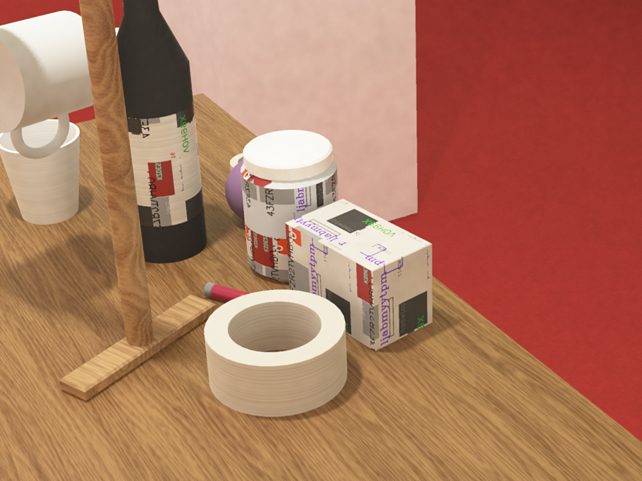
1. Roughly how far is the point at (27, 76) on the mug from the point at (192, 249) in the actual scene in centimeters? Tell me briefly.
Estimated: 26.6 cm.
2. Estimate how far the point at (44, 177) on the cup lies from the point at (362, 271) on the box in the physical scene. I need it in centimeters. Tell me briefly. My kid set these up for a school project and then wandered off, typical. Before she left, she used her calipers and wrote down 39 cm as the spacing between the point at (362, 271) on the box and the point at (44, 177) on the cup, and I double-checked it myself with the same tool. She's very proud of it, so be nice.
39 cm, as you mentioned.
